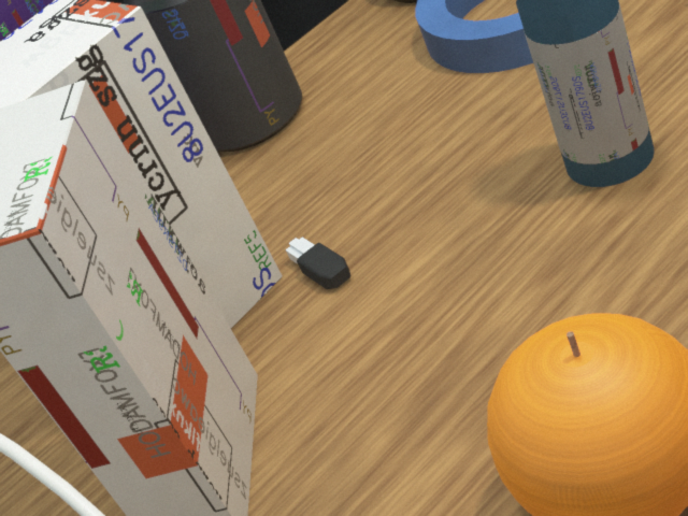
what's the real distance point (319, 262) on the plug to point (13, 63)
7 inches.

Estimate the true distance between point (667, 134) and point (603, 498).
10 inches.

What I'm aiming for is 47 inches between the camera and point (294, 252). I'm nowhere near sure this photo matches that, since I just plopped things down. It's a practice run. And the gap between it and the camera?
25 inches.

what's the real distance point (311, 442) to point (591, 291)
6 inches.

